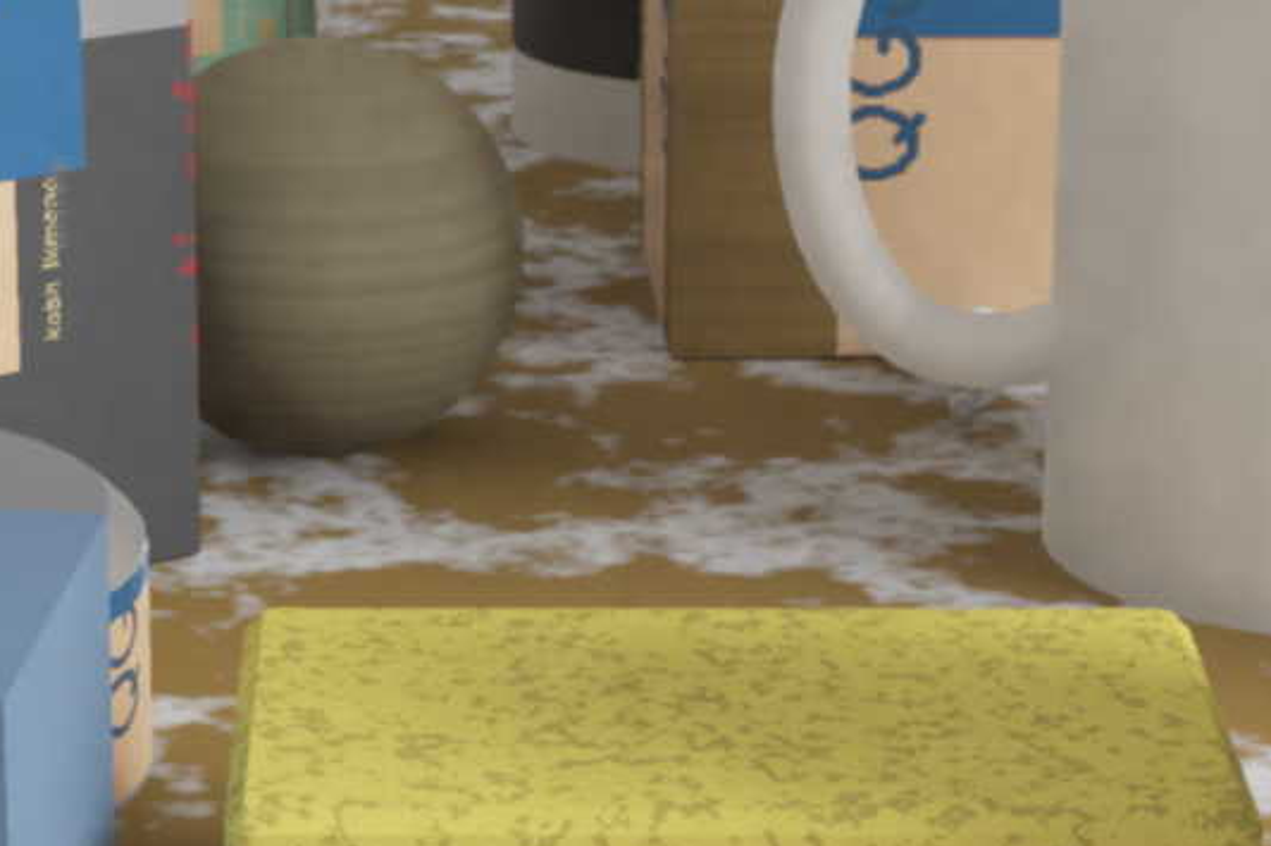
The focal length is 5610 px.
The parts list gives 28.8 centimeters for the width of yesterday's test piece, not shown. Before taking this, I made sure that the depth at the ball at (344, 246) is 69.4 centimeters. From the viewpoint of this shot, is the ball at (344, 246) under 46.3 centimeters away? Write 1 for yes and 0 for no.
0
